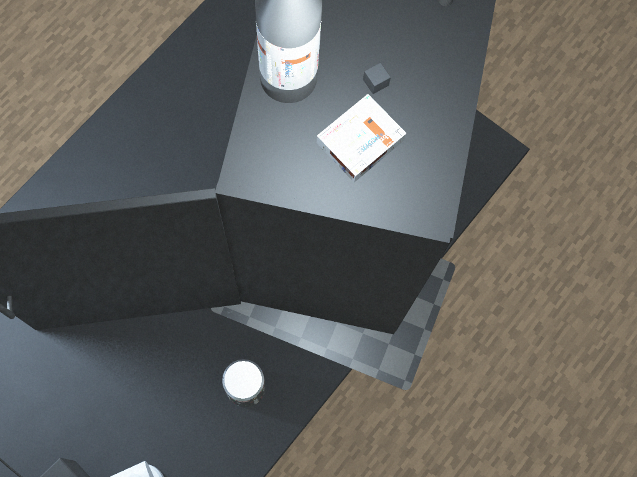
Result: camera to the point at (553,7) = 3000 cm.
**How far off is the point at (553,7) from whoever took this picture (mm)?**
I think there's been a mix-up: it looks like 3030 mm, not 3000 cm.

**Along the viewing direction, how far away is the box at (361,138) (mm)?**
Roughly 1167 mm.

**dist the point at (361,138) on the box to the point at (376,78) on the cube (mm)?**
Roughly 87 mm.

